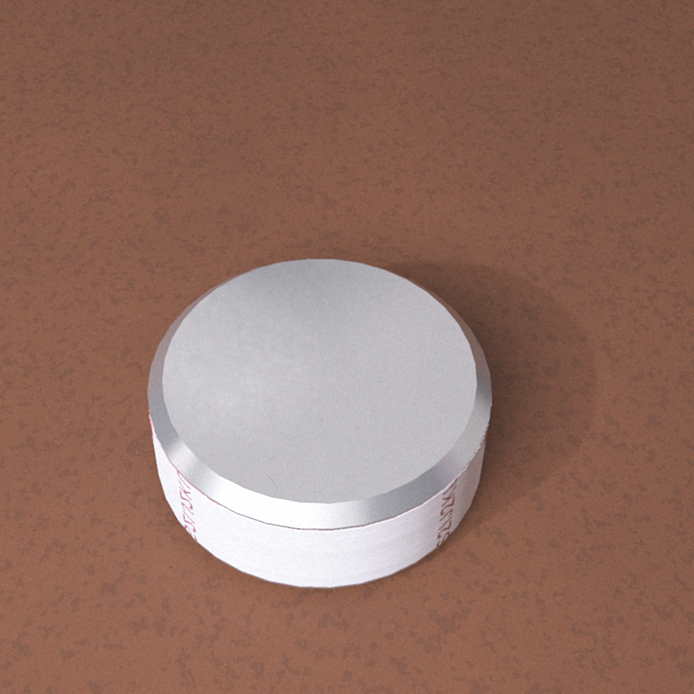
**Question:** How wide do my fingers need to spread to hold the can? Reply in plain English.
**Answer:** Around 0.081 meters, I'd say.

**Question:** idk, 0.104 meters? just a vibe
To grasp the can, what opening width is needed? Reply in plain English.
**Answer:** 0.081 meters wide.

